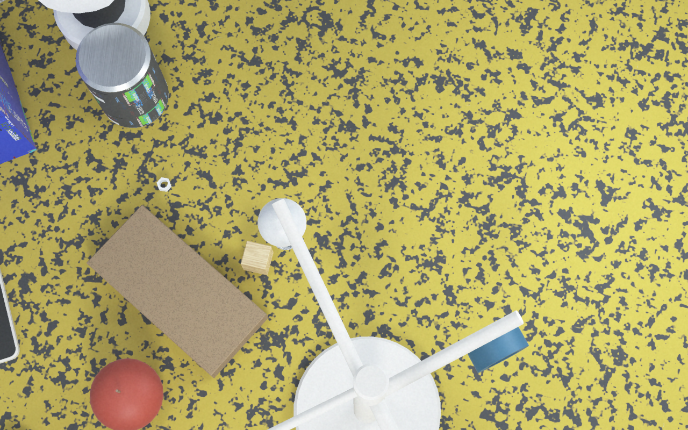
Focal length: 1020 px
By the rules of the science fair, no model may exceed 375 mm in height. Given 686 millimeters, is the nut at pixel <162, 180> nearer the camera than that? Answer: nope
